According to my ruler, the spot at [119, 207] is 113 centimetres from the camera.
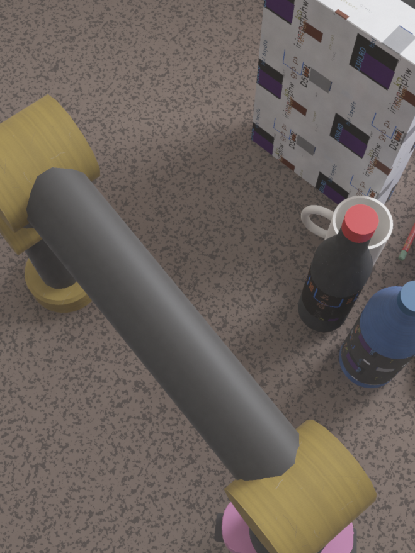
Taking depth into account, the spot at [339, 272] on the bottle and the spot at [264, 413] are 34.4 centimetres apart.
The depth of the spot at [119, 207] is 113 centimetres.
